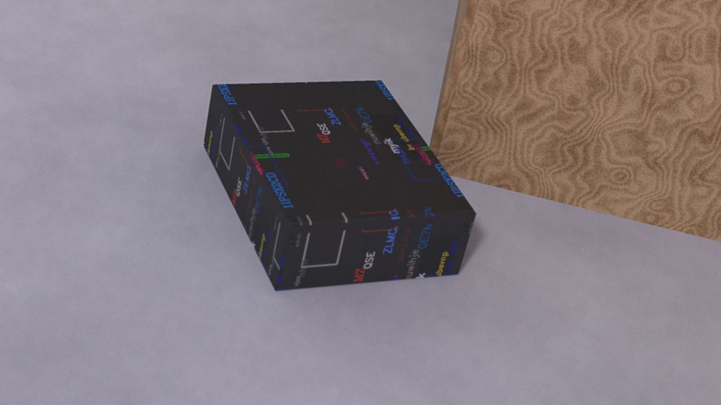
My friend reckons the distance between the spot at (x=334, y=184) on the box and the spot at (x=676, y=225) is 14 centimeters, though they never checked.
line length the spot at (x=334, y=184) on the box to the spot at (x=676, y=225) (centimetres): 16
